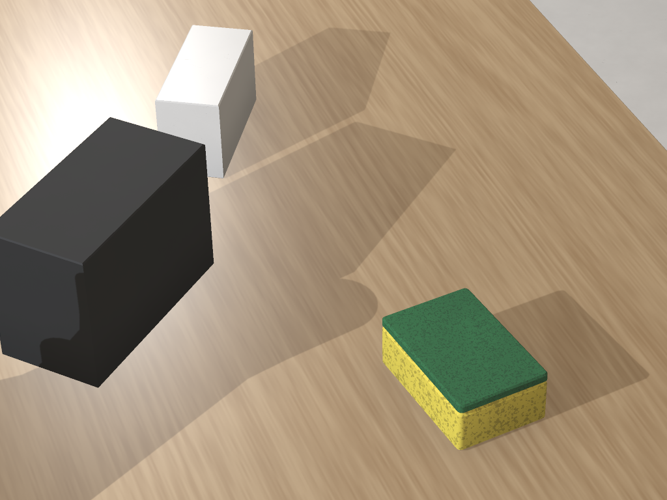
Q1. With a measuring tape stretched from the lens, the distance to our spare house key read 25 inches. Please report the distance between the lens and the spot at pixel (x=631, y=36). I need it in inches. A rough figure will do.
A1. 109 inches

